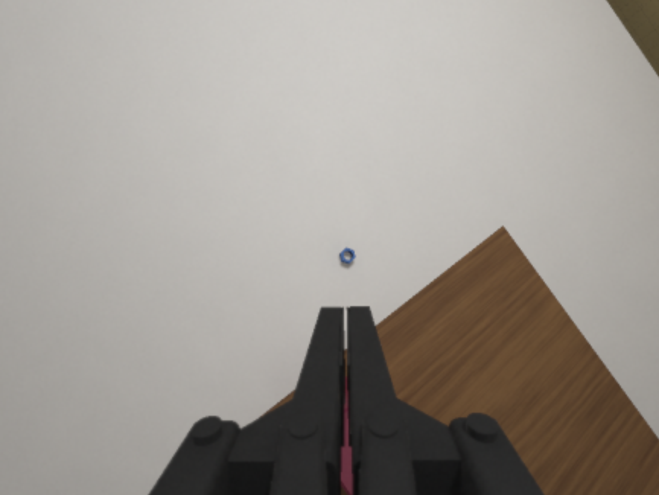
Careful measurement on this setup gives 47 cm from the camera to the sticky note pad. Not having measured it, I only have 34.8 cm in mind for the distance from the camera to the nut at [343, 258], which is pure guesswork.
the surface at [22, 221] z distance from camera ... 19.2 cm
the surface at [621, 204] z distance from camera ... 28.7 cm
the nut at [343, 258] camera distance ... 21.8 cm
